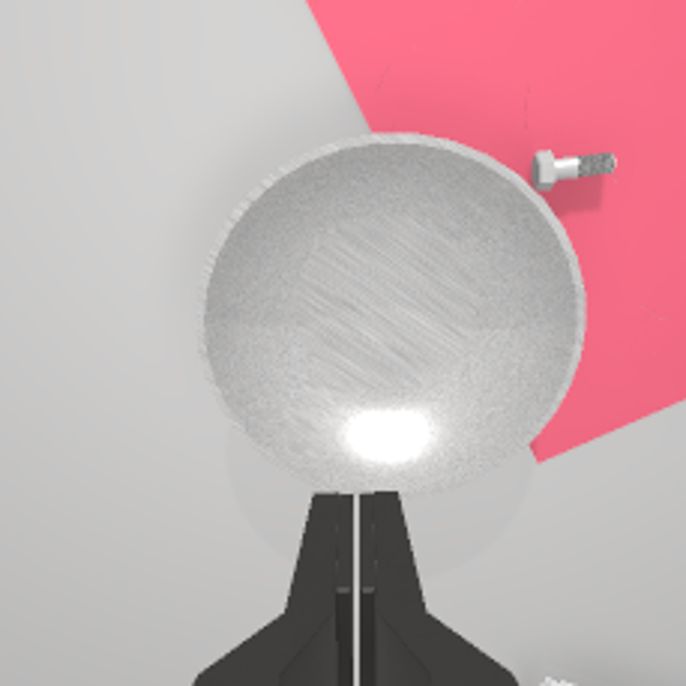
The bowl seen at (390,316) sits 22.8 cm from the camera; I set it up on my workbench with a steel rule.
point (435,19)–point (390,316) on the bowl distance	10.4 cm
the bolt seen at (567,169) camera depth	20.1 cm
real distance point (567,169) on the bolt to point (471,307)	6 cm
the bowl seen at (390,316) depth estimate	22.8 cm
